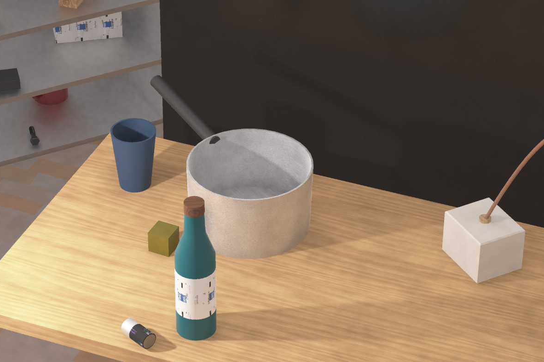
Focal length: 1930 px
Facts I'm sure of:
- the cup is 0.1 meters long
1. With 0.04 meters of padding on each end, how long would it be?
Going by the figure you gave, it's 0.18 meters.
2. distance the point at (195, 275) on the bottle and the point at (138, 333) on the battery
It comes to 0.11 meters.
